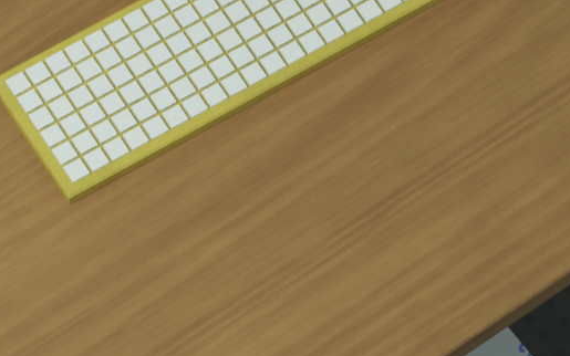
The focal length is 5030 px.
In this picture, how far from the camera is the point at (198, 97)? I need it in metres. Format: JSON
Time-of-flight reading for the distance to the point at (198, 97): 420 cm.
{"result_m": 4.2}
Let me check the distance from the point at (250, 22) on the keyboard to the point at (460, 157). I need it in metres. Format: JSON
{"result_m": 0.21}
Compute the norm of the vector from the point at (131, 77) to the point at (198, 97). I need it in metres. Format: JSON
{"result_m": 0.06}
